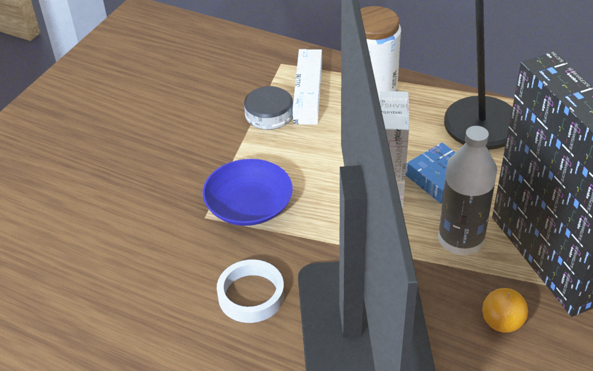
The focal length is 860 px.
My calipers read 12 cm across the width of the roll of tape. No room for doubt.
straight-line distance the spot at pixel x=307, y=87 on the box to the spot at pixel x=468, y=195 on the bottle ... 55.8 cm
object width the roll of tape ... 12 cm
